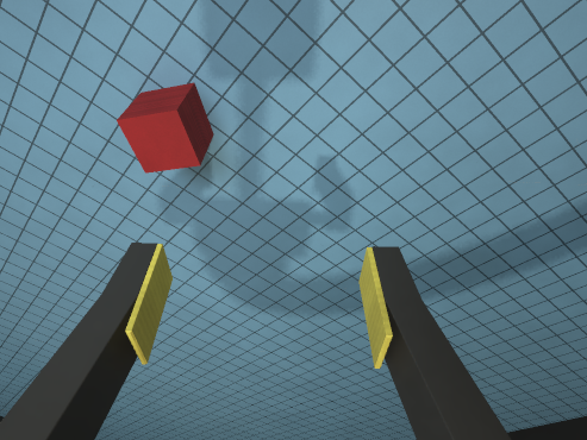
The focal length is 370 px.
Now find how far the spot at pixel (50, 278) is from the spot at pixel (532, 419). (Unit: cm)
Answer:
~59.5 cm
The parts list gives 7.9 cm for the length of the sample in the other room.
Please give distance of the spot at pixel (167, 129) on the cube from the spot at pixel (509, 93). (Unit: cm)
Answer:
~18.7 cm
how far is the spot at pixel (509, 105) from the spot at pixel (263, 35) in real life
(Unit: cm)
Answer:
~14.2 cm
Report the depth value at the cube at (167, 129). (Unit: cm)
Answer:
~19 cm
